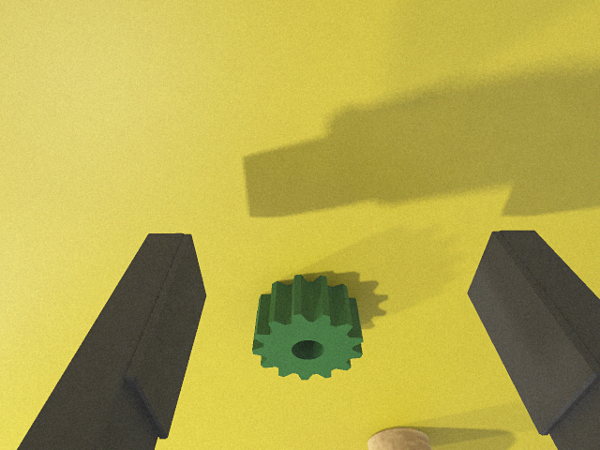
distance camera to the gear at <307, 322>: 5 inches
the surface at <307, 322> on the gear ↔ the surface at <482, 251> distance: 3 inches
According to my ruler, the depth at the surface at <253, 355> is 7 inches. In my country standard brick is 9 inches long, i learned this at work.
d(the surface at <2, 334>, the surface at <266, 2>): 7 inches
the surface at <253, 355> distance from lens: 7 inches
